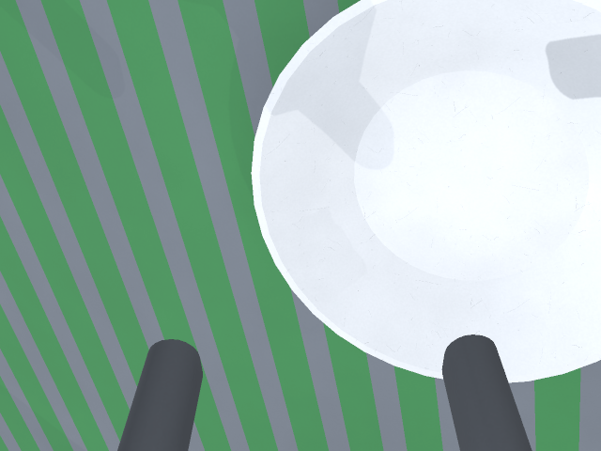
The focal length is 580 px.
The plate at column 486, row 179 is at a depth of 196 mm.
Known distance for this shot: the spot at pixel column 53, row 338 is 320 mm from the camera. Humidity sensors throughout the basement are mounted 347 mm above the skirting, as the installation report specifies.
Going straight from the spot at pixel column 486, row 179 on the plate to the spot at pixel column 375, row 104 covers 46 mm.
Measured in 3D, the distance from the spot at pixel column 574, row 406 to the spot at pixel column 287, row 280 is 128 mm.
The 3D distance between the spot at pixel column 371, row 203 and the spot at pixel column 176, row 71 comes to 88 mm.
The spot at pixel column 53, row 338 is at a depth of 320 mm.
